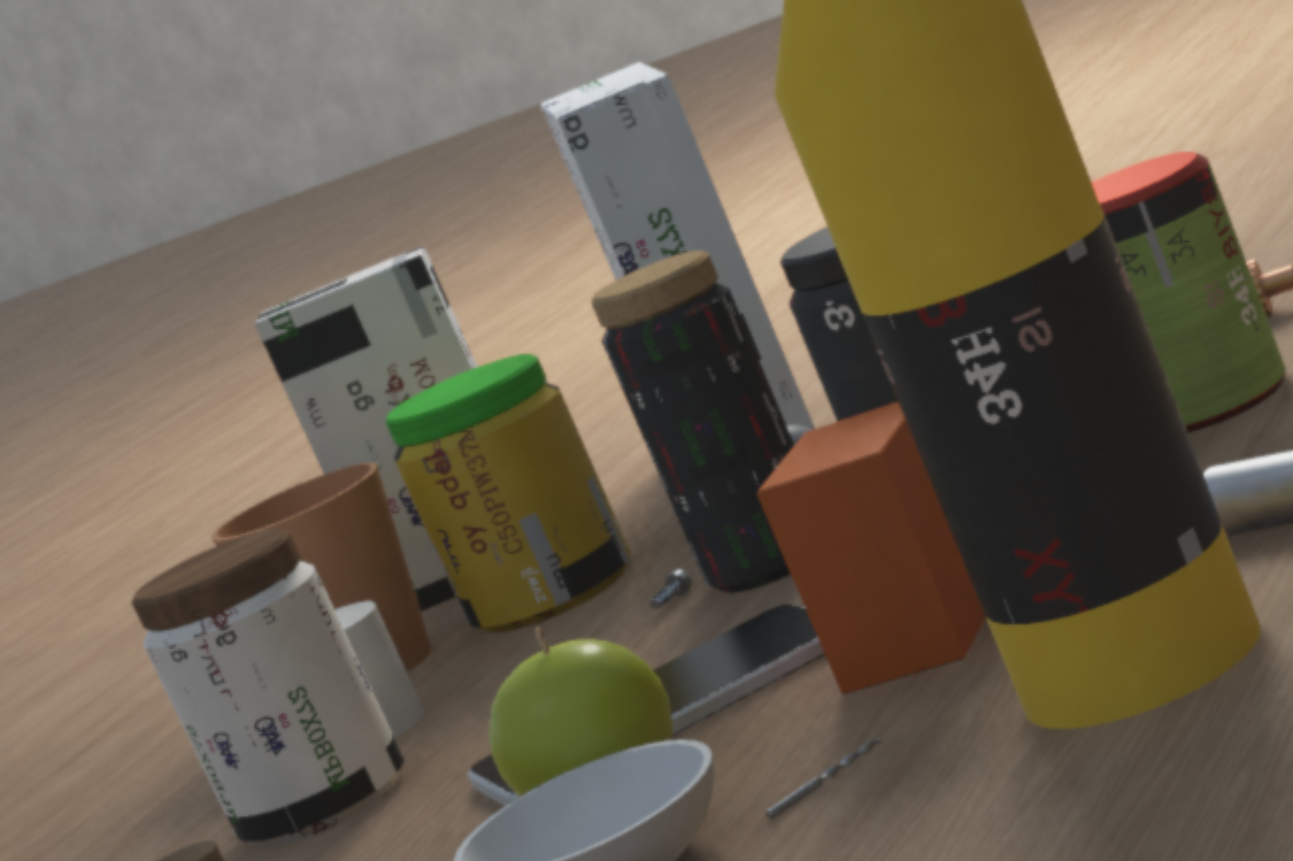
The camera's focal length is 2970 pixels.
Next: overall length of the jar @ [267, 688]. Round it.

13 cm

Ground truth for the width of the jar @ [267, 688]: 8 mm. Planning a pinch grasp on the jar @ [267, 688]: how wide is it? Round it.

Roughly 8 cm. The 8 mm figure must have the wrong number or unit.

